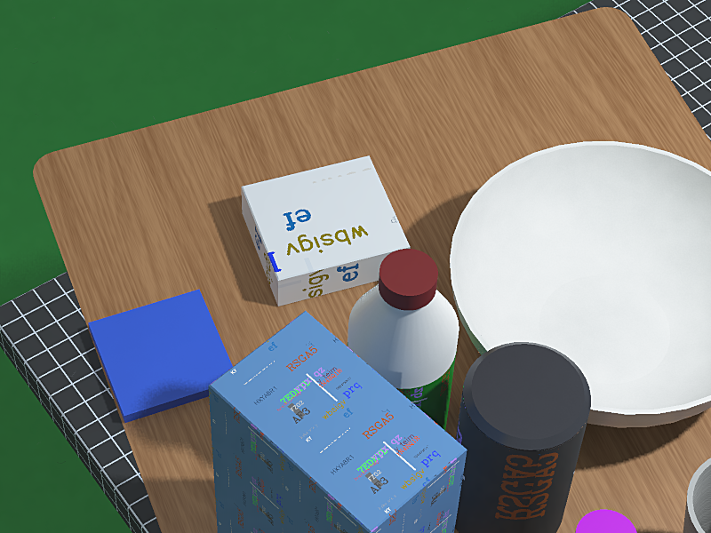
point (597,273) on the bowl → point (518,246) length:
5.3cm
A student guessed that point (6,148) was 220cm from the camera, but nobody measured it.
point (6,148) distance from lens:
231.3cm
